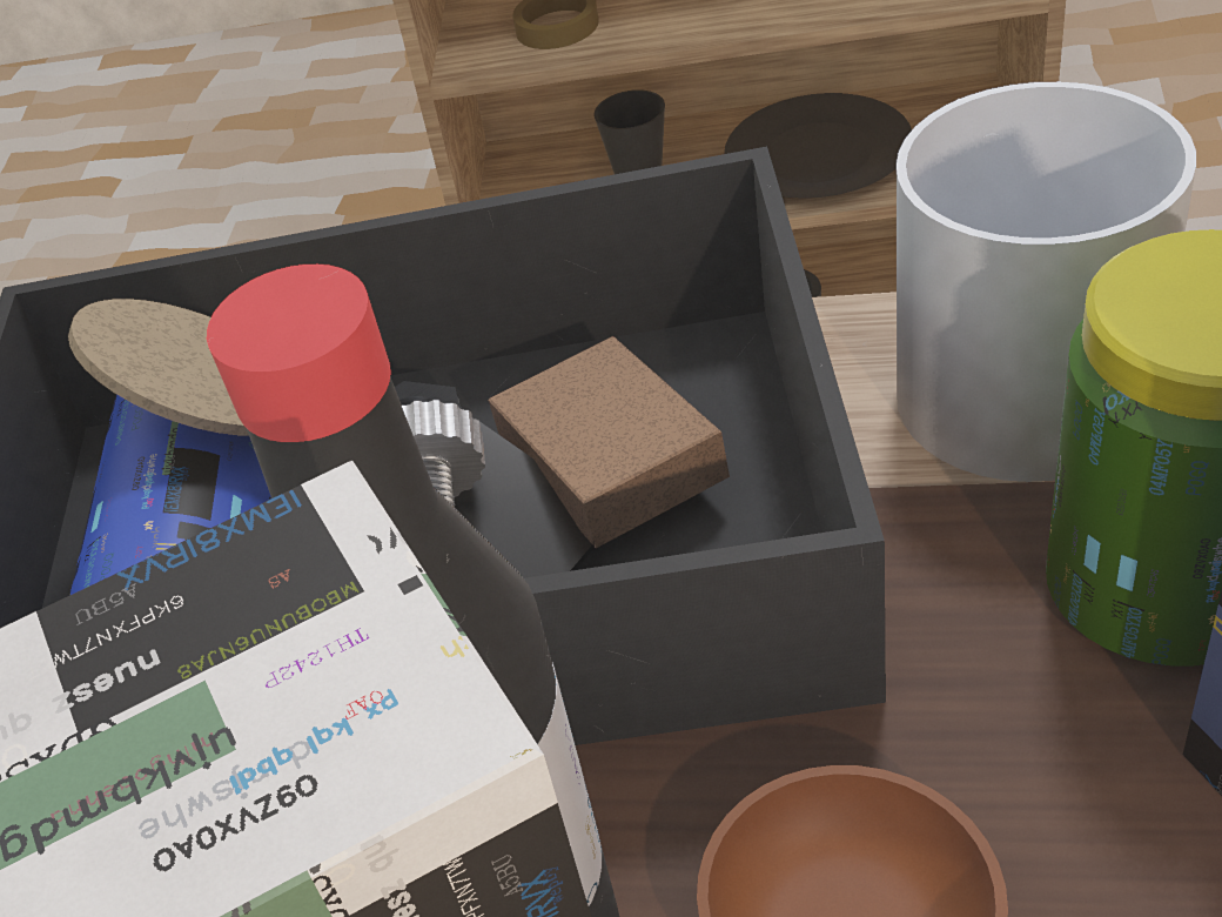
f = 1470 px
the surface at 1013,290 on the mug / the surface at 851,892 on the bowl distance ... 18.9 cm
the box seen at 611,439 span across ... 5.6 cm
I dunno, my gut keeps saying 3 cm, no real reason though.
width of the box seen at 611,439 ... 5.6 cm
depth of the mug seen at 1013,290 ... 45.5 cm
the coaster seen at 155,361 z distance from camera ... 50.5 cm
